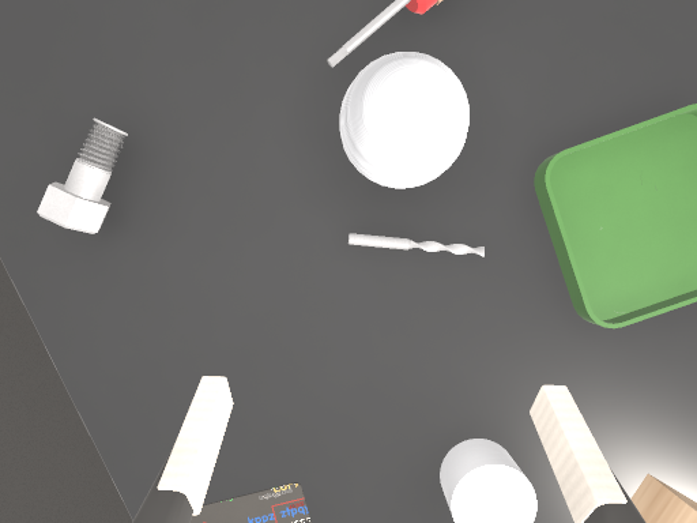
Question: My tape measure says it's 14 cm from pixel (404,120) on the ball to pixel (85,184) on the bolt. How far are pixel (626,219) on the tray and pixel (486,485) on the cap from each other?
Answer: I get 13.8 cm.

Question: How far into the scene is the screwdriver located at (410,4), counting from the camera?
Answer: 17 cm from the camera.

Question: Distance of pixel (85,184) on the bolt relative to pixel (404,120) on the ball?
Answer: That's given as 14 cm.

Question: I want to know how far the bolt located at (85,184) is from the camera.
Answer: 16.6 cm.

